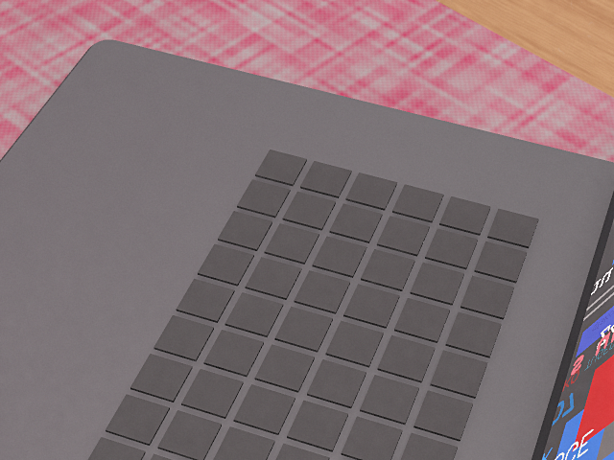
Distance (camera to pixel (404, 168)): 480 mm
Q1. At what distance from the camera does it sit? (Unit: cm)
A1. 48 cm

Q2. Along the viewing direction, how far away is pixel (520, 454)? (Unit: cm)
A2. 39.4 cm

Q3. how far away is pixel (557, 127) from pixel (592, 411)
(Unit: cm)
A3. 17 cm

